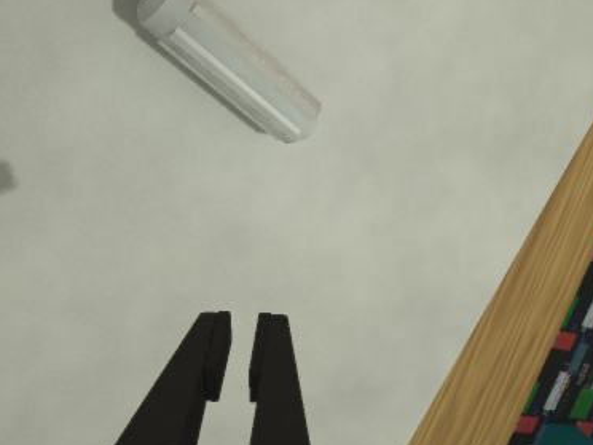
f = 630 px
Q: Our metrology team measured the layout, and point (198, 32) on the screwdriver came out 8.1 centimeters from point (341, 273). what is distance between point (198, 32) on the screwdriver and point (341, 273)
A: 8.1 centimeters
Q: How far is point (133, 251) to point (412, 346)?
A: 9.4 centimeters
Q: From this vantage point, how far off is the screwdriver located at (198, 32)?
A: 12.6 centimeters
